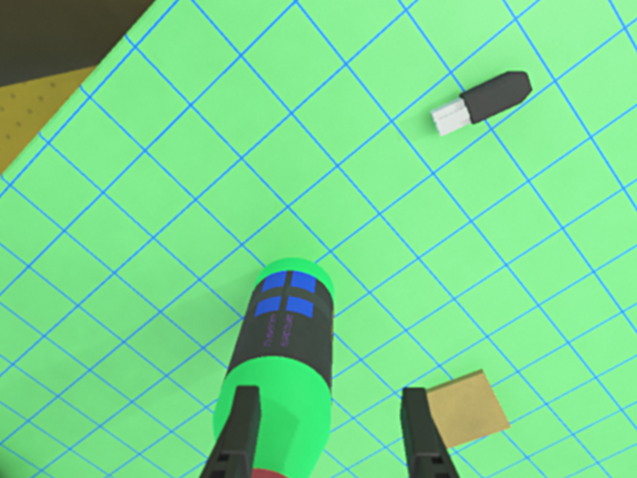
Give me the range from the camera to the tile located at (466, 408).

30.5 cm

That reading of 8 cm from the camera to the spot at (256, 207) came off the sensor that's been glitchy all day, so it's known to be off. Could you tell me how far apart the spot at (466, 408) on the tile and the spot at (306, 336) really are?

15.4 cm

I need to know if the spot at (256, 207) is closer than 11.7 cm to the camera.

no

